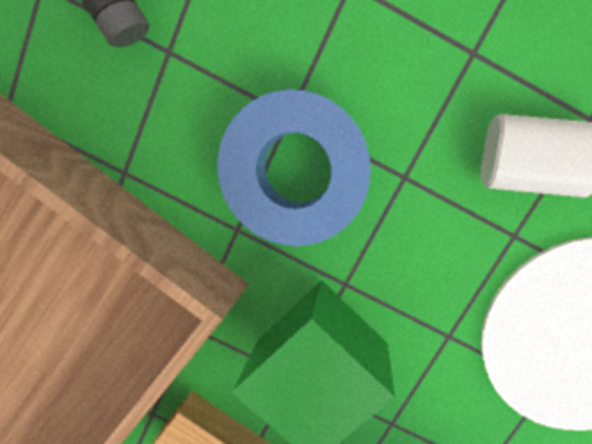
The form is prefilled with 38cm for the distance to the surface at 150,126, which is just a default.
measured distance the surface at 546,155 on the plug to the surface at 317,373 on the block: 12.7cm
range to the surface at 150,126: 21.1cm
